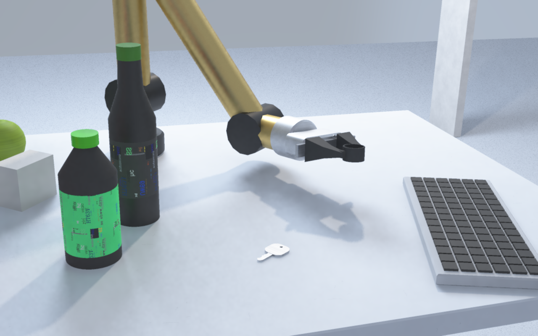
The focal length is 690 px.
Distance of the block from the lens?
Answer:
92.9 cm
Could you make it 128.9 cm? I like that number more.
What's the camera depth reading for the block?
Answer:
92.9 cm
